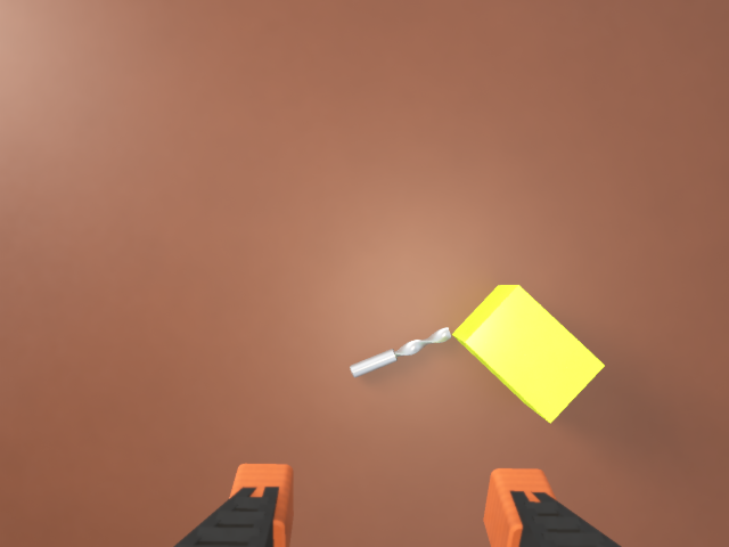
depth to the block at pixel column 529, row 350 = 308 millimetres
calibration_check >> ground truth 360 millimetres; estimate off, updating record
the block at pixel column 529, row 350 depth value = 360 millimetres
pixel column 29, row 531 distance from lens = 425 millimetres
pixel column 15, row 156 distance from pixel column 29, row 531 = 304 millimetres
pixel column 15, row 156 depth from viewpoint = 434 millimetres
